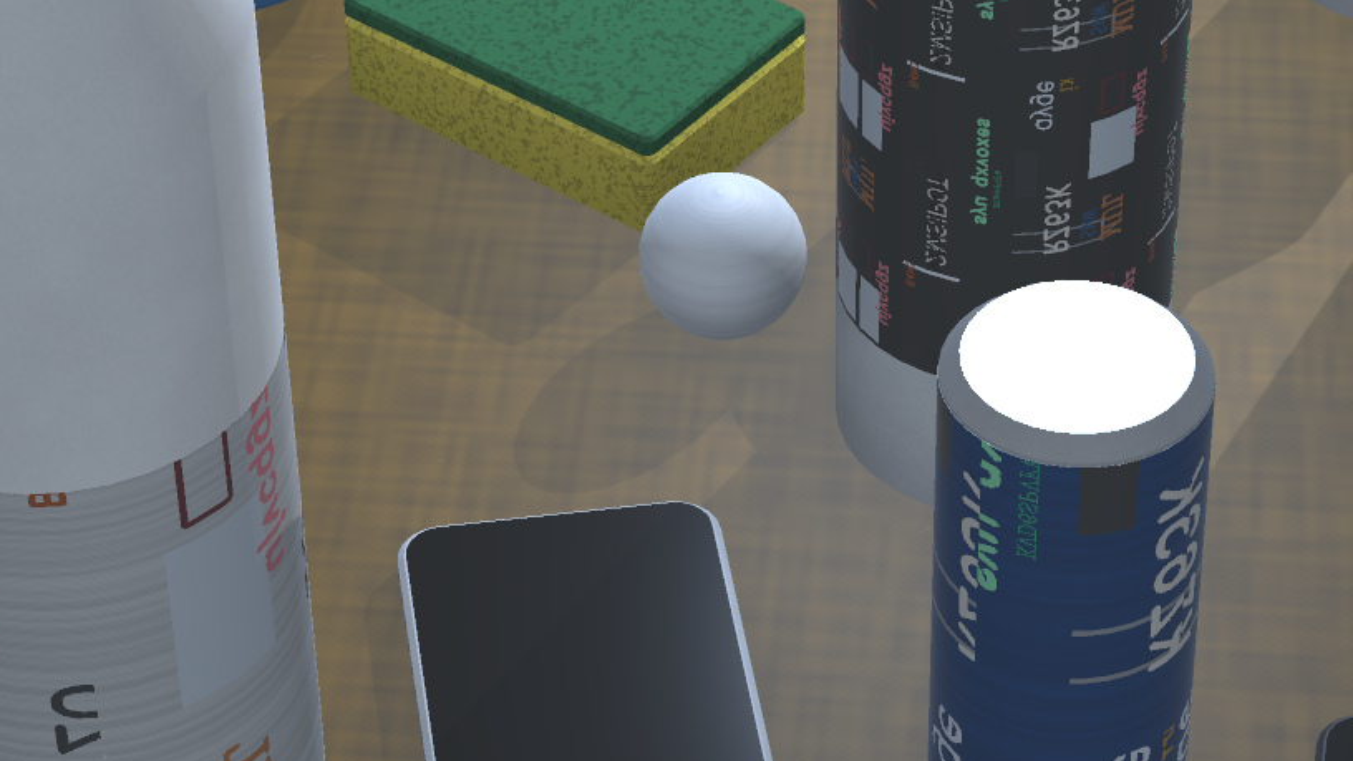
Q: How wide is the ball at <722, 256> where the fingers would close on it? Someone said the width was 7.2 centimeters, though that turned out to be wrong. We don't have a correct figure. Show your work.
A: Depth ≈ 109.2 cm
Endpoints: (639, 256), (806, 256)
Size in pixels = 806 - 639 = 167 px
Focal length ≈ 4650 px
Actual size = depth × size in pixels / focal length = 109.2 × 167 / 4650 = 3.9 cm
